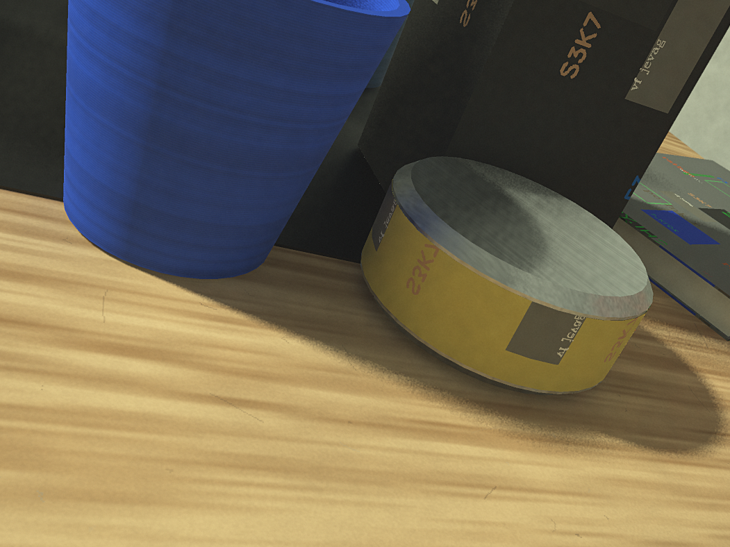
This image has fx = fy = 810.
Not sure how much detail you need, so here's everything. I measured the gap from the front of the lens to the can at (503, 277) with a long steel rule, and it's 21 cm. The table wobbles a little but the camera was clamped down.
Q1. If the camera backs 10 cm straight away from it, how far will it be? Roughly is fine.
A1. It works out to 31 cm.

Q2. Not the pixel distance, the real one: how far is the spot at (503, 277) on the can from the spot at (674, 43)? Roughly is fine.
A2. Straight line: 13 cm.

